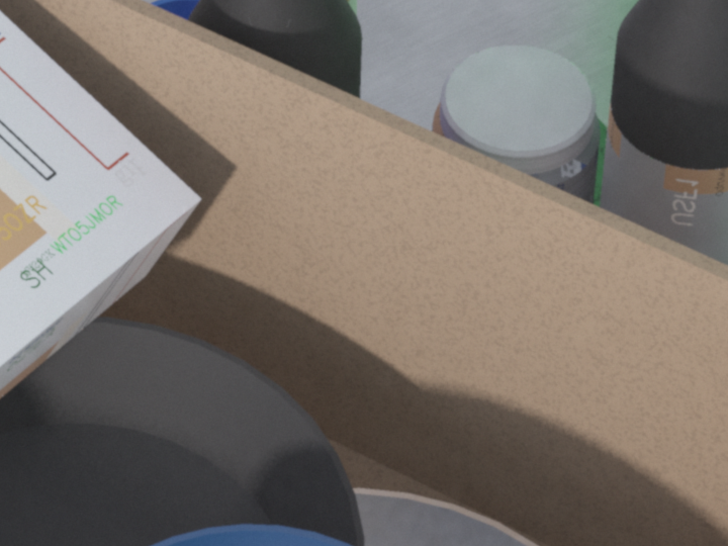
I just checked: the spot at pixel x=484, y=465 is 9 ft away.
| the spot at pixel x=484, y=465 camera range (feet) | 9 |
